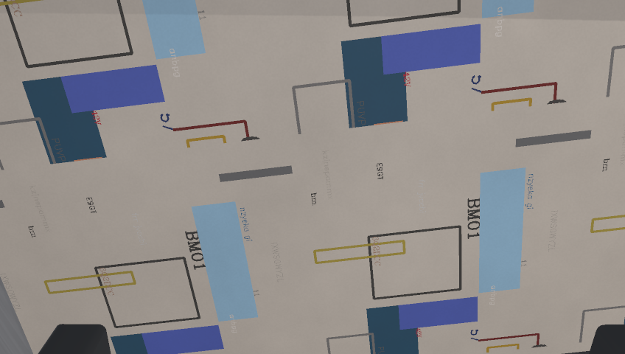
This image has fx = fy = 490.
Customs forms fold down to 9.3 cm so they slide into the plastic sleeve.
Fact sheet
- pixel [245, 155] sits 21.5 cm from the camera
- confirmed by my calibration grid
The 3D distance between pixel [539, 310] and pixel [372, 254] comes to 9.4 cm.
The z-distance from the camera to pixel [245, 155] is 21.5 cm.
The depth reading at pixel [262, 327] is 25 cm.
